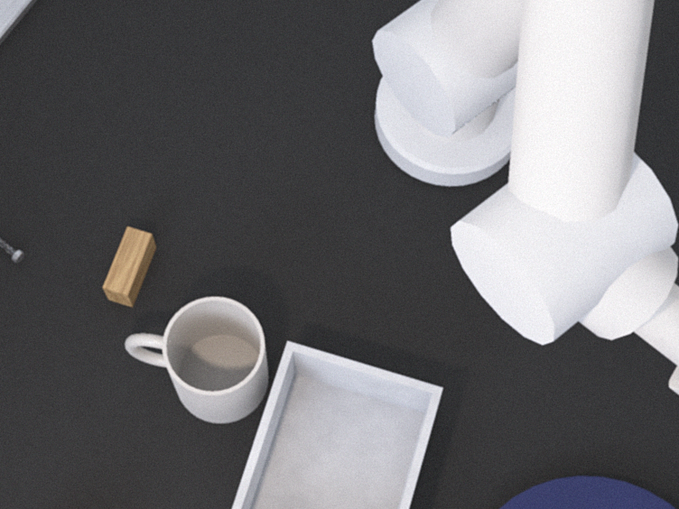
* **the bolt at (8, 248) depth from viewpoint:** 1103 millimetres
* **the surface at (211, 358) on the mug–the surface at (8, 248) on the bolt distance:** 206 millimetres
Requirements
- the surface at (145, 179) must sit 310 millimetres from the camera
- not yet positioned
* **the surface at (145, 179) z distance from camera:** 1138 millimetres
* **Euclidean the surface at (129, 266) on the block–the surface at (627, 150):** 457 millimetres
